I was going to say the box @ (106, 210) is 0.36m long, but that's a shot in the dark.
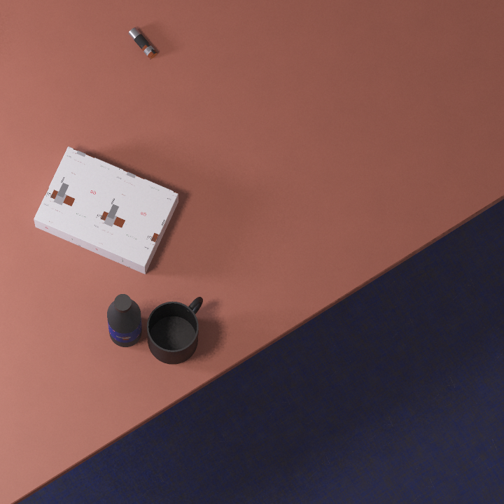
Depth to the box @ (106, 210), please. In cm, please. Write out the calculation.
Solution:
Actual span ≈ 22.6 cm
Edge pixels: (49, 185), (162, 234)
Apparent span = sqrt((162 - 49)^2 + (234 - 185)^2) = 123 px
Focal length ≈ 2450 px
Distance = focal length * actual span / apparent span = 2450 * 22.6 / 123 = 450.2 cm
